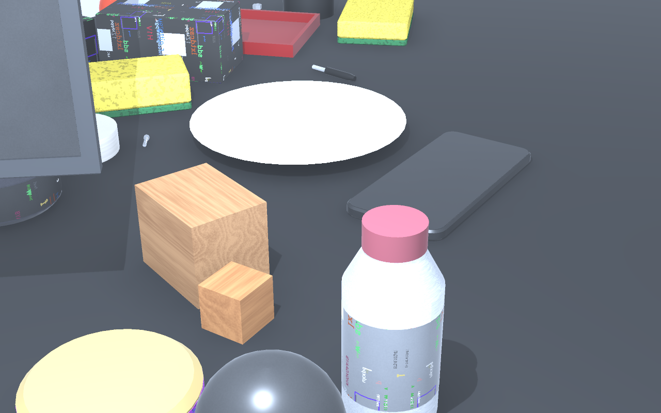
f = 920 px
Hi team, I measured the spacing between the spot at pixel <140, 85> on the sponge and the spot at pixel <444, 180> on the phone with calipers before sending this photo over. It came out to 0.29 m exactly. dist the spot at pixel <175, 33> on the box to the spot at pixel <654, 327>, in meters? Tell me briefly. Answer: I get 0.526 m.
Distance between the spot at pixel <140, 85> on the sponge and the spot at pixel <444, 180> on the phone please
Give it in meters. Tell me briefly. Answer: Straight line: 0.29 m.
